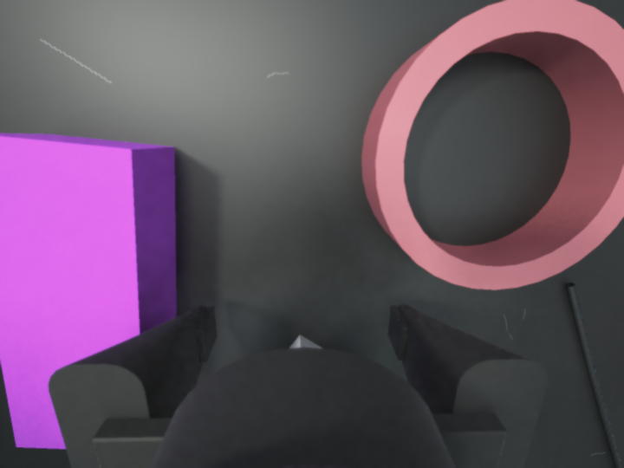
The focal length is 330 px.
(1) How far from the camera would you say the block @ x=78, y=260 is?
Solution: 101mm
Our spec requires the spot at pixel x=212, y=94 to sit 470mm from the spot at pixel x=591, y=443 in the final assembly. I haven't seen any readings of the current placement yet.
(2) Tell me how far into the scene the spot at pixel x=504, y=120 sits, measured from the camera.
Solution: 129mm
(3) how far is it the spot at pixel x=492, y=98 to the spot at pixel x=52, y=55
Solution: 162mm
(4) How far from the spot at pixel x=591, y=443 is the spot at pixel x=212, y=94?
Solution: 257mm
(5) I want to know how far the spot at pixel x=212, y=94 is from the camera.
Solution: 121mm
